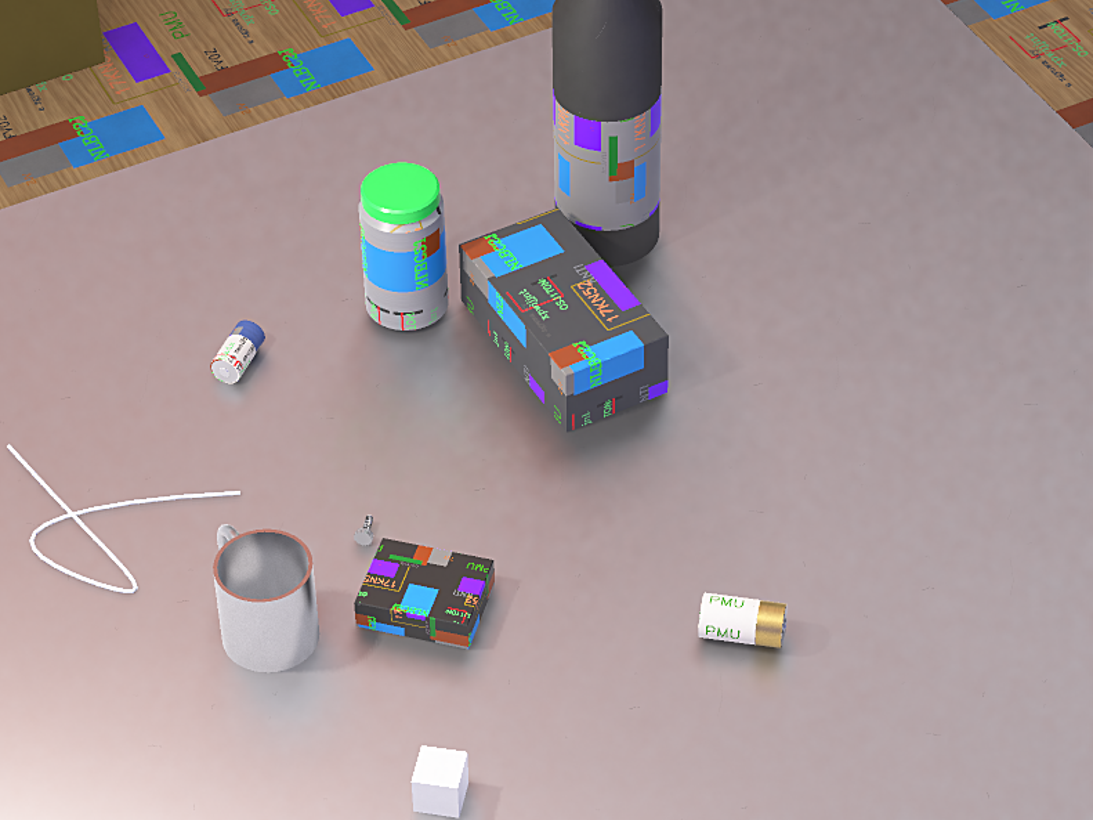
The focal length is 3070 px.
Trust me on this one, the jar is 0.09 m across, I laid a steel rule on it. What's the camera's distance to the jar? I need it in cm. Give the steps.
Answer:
Physical span = 9.0 cm, as given
Opposite edges: (362, 248), (445, 244)
Apparent span = sqrt((445 - 362)^2 + (248 - 244)^2) = 83 px
Distance = focal length * physical span / apparent span = 3070 * 9.0 / 83 = 332.9 cm
